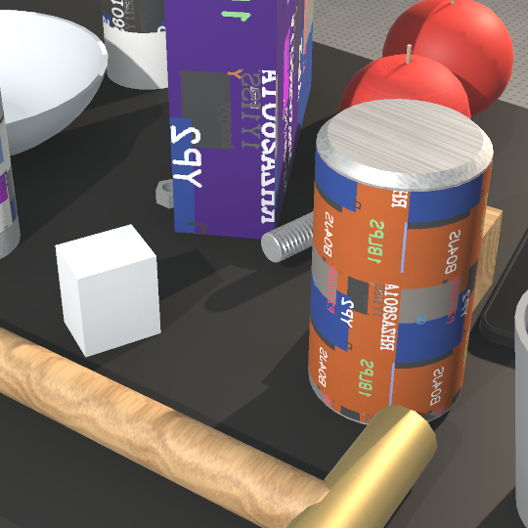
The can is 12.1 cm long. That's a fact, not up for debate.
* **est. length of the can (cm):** 12.1
